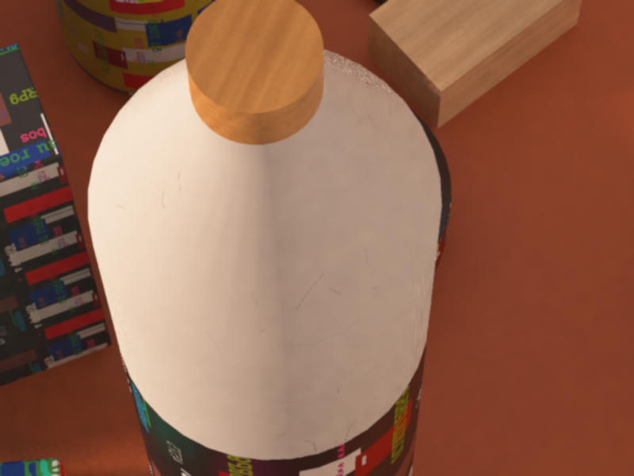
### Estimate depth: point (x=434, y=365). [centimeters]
It's roughly 78.3 cm from the lens.

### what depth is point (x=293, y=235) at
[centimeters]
Close to 51.3 cm.

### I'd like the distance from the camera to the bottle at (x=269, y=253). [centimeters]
I'd estimate 51.5 cm.

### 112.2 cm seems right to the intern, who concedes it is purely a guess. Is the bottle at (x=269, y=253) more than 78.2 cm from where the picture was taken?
no

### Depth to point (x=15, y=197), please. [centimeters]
It's 65.2 cm away.

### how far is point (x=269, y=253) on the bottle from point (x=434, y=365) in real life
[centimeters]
About 27.6 cm.

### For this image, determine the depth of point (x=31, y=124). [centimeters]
Estimated at 64.3 cm.

